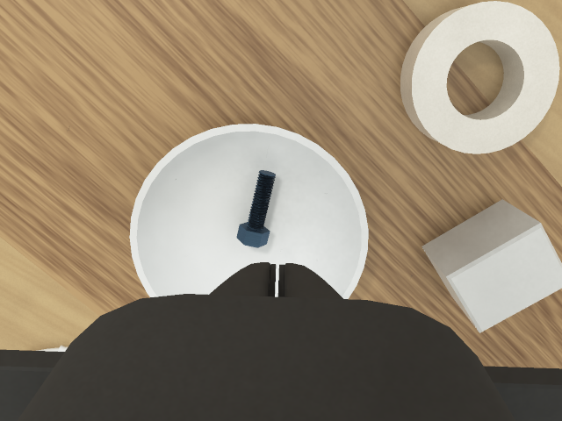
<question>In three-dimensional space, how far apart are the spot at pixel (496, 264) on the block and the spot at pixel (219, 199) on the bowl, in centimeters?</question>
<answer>12.4 centimeters</answer>
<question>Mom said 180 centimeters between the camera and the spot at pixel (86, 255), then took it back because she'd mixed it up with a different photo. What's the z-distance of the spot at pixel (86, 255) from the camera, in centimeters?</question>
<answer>24.7 centimeters</answer>
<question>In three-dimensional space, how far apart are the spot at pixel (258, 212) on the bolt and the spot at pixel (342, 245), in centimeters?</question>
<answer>4.1 centimeters</answer>
